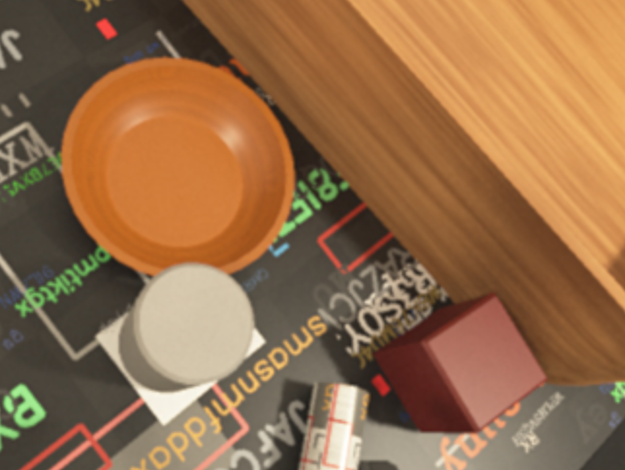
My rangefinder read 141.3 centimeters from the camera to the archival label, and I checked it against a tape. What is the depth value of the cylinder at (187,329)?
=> 15.7 centimeters.
